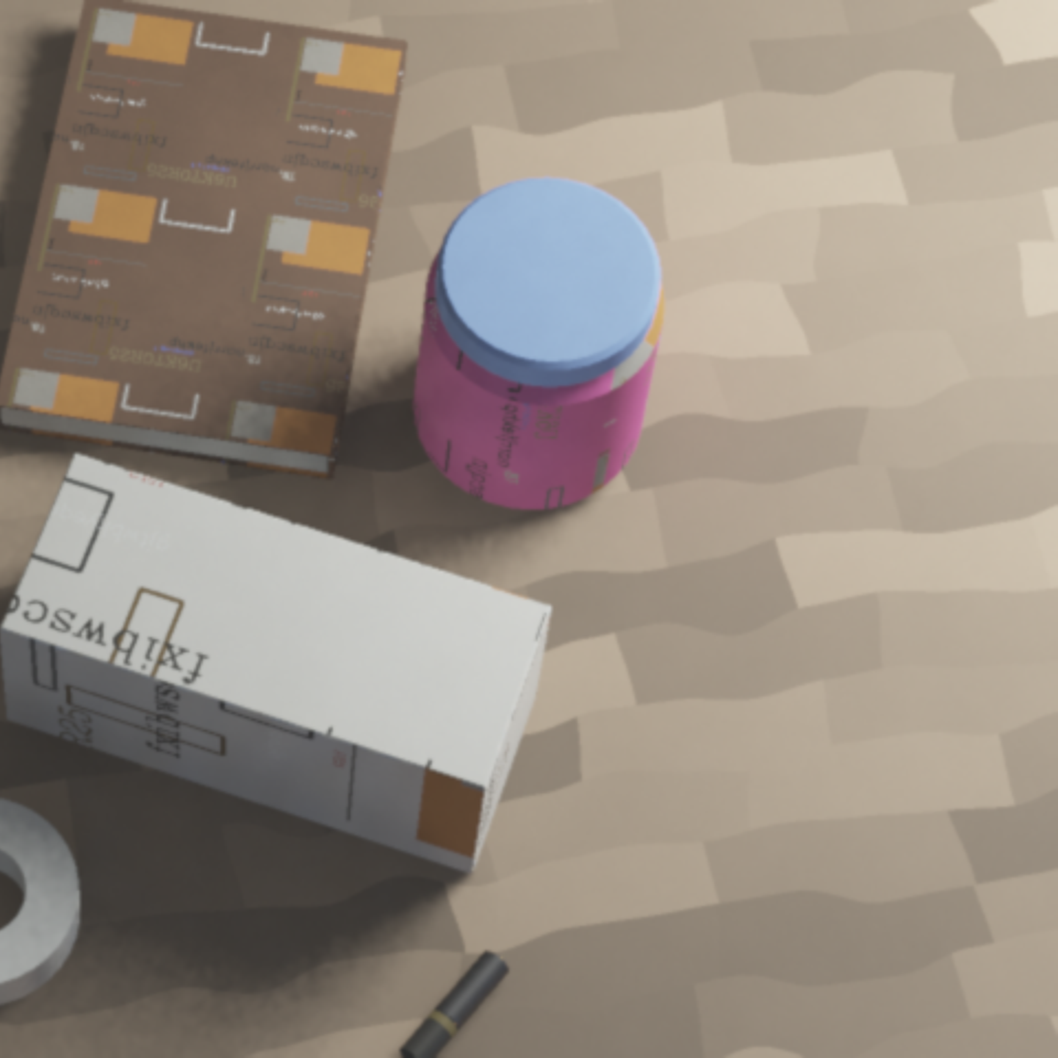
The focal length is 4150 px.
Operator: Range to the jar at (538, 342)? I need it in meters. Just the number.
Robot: 1.33
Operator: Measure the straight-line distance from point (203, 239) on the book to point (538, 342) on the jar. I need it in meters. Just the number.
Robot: 0.16
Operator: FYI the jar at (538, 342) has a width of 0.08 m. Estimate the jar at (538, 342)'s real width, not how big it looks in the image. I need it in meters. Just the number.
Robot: 0.08
